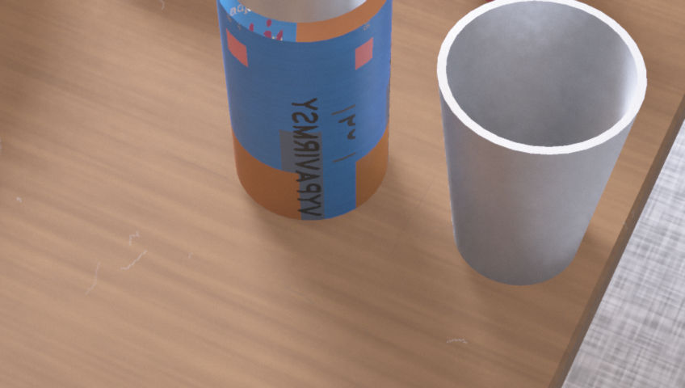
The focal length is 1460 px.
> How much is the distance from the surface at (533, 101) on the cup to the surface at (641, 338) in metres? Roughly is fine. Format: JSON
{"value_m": 0.76}
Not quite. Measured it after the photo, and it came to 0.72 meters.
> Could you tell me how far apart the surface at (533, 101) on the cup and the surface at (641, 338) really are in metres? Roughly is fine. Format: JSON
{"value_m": 0.72}
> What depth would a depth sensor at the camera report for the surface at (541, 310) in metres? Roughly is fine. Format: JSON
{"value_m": 0.53}
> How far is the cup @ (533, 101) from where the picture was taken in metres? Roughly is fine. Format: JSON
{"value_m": 0.53}
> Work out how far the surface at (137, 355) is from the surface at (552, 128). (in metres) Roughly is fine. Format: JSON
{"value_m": 0.17}
